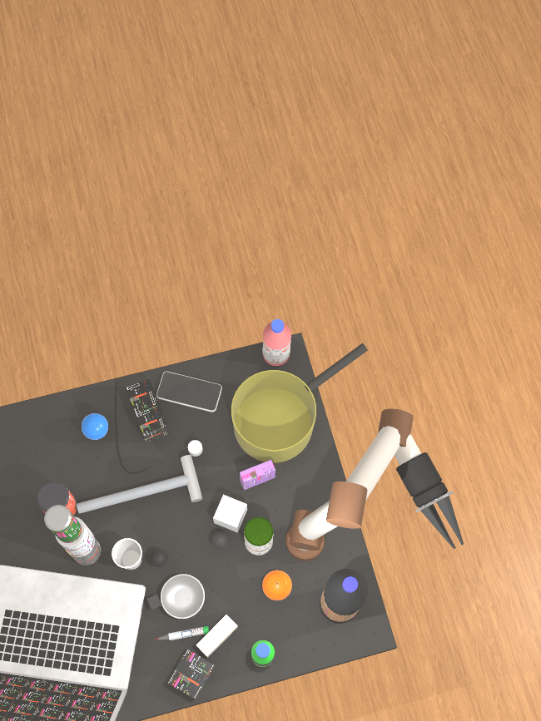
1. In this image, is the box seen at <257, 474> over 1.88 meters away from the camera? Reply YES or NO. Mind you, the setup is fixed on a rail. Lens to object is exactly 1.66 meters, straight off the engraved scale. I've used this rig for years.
NO
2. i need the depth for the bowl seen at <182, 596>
1.64 meters
